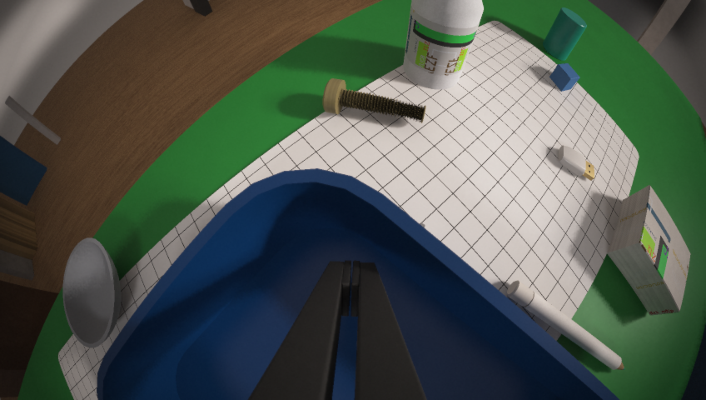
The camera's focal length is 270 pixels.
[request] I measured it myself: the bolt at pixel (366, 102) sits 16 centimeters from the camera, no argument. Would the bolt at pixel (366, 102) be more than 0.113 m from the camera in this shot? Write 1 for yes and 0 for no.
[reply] 1
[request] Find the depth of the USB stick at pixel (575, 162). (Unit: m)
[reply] 0.147 m
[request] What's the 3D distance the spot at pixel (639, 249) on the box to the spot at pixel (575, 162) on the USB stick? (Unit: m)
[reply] 0.08 m
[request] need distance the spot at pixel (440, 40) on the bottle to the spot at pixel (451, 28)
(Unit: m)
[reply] 0.012 m
